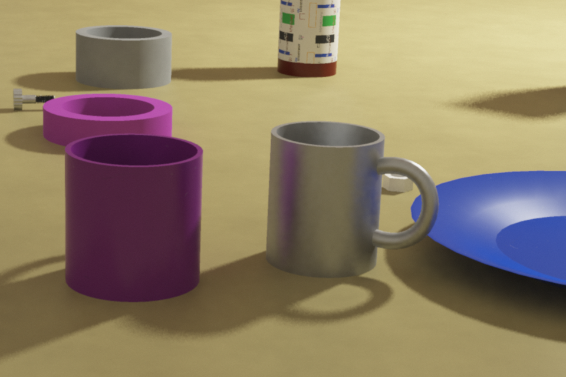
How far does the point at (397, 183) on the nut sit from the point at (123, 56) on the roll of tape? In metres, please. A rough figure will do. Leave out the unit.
0.41

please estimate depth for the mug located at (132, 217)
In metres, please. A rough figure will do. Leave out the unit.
0.67

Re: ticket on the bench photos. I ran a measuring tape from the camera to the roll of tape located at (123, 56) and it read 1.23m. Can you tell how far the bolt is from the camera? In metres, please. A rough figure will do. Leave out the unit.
1.13

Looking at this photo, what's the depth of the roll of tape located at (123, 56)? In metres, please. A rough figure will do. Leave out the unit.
1.23

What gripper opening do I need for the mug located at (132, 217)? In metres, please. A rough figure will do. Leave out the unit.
0.07

